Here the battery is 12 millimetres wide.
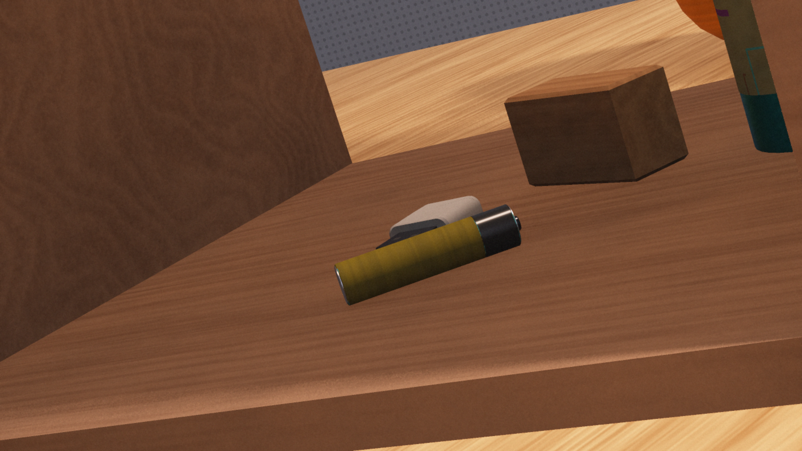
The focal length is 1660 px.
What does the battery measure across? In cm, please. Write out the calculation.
Actual size ≈ 1.2 cm (your figure)
Answer: 1.2 cm
